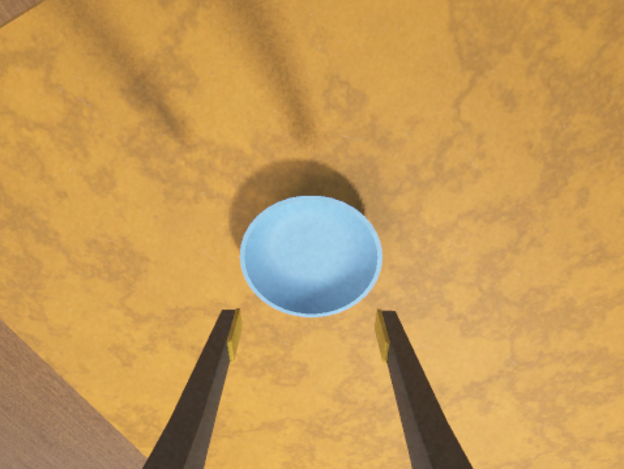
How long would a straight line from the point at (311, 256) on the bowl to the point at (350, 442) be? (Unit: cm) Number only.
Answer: 22.6
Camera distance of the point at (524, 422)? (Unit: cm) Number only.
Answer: 32.3
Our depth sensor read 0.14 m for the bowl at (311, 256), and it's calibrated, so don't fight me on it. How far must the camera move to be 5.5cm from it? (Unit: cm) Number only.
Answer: 8.5
